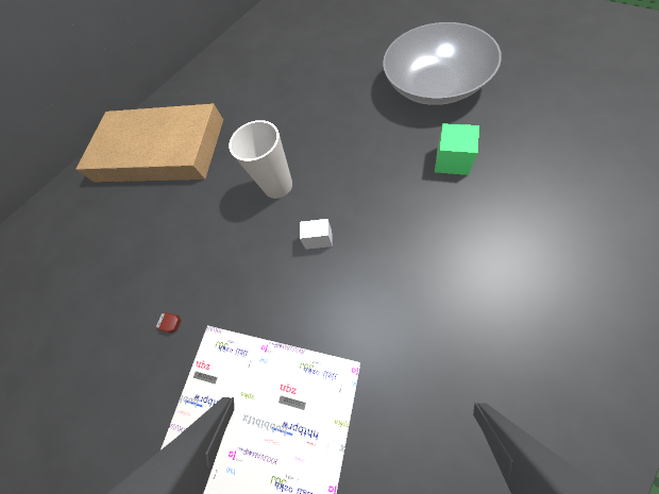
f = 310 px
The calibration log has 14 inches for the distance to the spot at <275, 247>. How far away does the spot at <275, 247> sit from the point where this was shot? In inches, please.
The depth is 14 inches.
